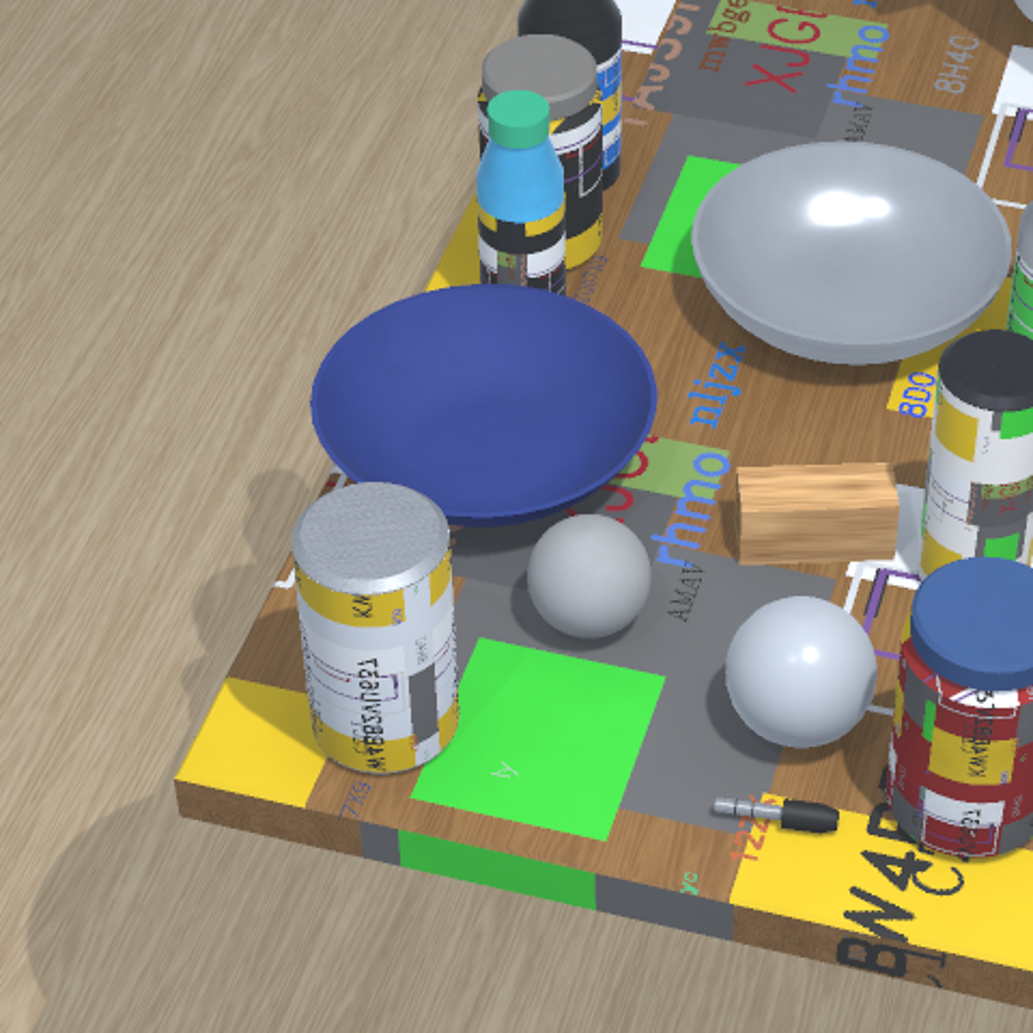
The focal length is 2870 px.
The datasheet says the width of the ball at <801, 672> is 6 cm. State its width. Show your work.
Physical span ≈ 6.0 cm (given)
There's nothing to calculate: the width is 6.0 cm.
